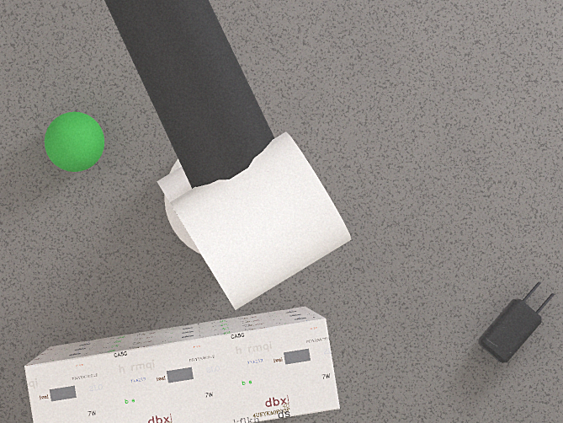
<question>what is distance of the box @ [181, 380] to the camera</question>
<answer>149 centimetres</answer>
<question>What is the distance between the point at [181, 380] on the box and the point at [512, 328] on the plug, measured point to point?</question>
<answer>34 centimetres</answer>
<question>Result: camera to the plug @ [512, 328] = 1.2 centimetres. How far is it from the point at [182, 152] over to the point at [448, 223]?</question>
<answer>50 centimetres</answer>
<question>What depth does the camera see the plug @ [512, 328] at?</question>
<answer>It looks closer to 175 centimetres, so I'd double-check that 1.2 centimetres.</answer>
